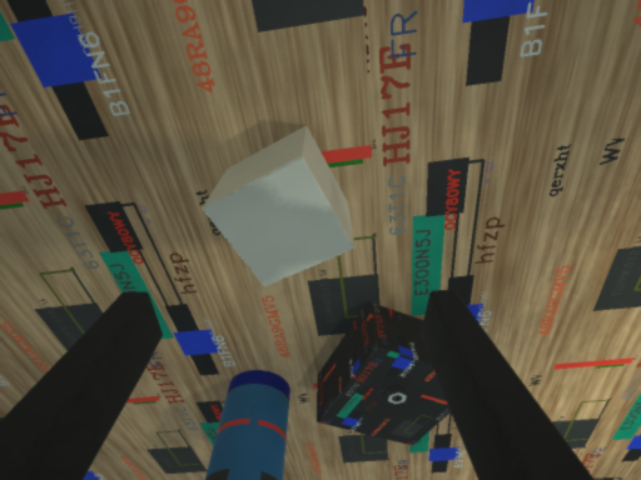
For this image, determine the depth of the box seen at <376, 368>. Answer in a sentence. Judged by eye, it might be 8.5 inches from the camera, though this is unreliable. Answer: I'd say 9.7 inches.
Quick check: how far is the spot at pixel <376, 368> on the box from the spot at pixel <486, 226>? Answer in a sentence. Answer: It's about 5.1 inches.
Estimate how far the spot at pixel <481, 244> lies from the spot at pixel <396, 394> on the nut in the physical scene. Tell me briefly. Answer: 5 inches or so.
